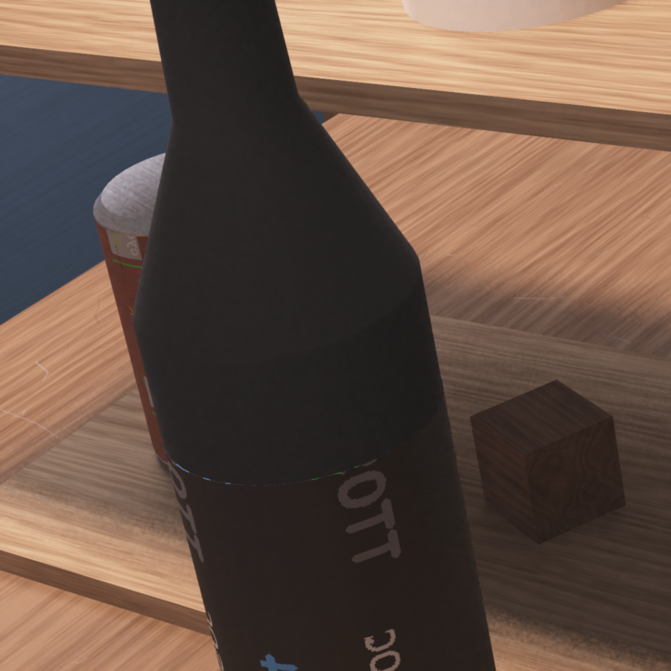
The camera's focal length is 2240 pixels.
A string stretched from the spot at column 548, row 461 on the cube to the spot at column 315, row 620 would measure 200 mm.
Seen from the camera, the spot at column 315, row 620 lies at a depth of 581 mm.
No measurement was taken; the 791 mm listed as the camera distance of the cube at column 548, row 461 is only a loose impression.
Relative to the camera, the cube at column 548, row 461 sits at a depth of 762 mm.
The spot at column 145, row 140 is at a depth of 1219 mm.
